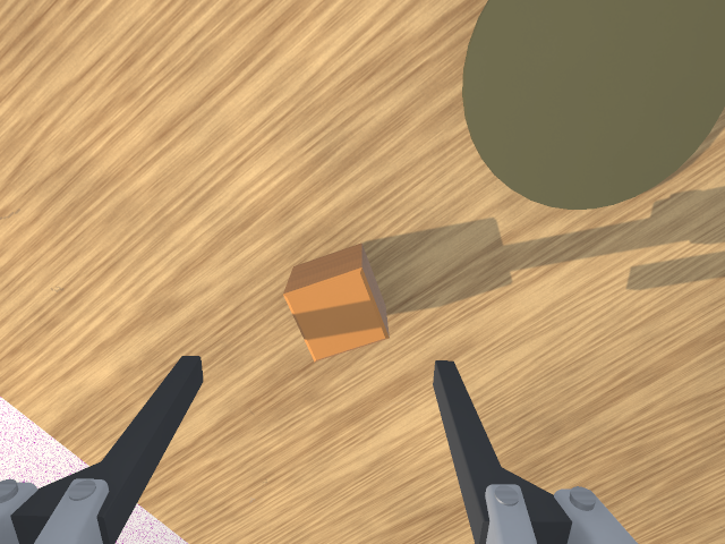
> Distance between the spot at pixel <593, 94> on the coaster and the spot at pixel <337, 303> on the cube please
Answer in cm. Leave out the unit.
10.7
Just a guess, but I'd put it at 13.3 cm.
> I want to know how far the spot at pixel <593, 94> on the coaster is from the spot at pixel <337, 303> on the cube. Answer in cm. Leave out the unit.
10.7
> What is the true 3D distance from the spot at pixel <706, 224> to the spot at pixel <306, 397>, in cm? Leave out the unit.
16.9
